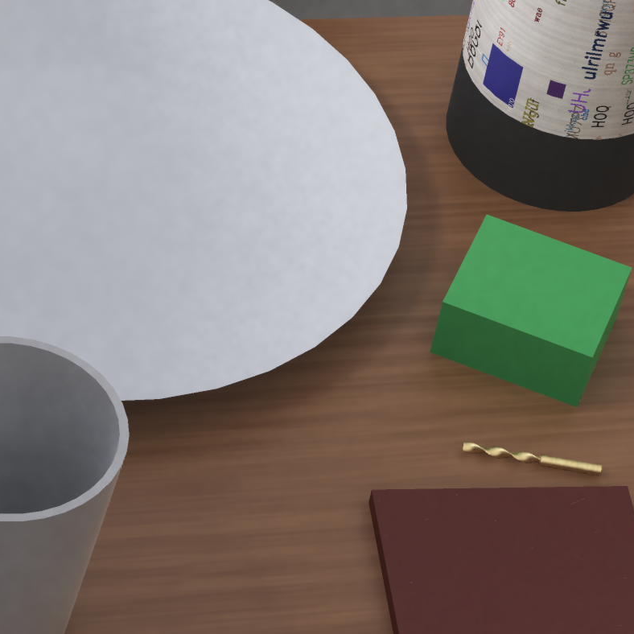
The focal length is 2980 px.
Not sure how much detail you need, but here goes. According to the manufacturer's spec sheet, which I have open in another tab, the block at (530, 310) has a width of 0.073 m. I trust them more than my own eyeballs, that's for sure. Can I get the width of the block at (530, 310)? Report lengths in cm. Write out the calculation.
Real size = 7.3 cm (as stated)
No estimate is needed, so the answer is 7.3 cm.
